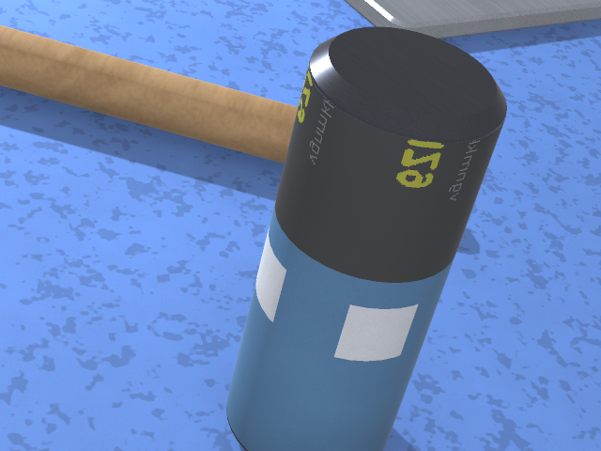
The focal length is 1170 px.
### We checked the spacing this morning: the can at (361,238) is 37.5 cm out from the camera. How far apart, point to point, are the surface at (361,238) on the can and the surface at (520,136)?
35 cm

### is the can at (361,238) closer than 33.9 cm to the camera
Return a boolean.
false

